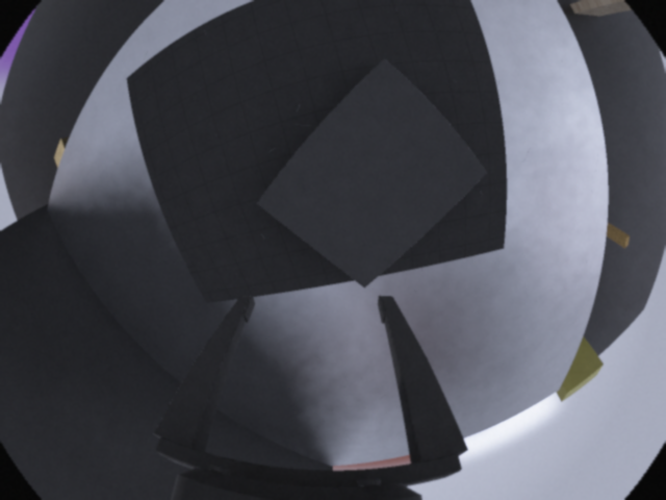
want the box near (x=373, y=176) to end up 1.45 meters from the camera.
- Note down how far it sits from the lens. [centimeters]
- Estimated at 19.5 centimeters.
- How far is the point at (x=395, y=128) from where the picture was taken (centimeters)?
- Somewhere near 17.5 centimeters.
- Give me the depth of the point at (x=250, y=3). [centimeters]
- The point at (x=250, y=3) sits about 14 centimeters away.
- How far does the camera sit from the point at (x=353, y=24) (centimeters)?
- Somewhere near 15.5 centimeters.
